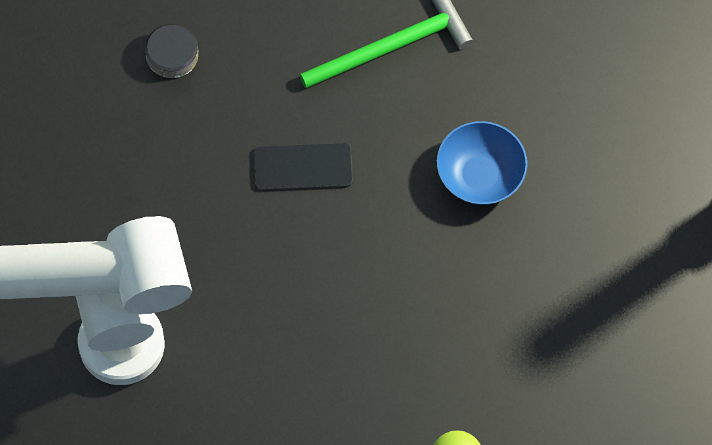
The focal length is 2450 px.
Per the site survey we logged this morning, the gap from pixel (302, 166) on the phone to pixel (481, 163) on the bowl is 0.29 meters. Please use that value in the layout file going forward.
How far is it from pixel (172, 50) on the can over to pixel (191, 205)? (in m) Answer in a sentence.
It comes to 0.26 meters.

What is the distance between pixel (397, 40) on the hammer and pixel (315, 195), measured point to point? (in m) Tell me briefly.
Straight line: 0.3 meters.

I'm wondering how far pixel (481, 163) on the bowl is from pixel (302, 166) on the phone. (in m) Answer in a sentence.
I get 0.29 meters.

